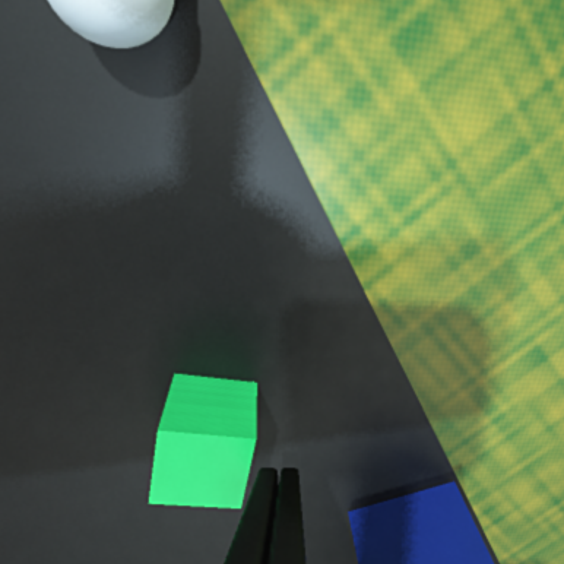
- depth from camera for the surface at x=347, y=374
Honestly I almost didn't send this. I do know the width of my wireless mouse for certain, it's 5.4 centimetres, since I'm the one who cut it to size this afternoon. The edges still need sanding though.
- The depth is 13.6 centimetres.
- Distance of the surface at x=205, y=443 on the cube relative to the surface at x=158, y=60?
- About 8.7 centimetres.
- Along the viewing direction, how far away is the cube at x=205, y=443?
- Estimated at 11.4 centimetres.
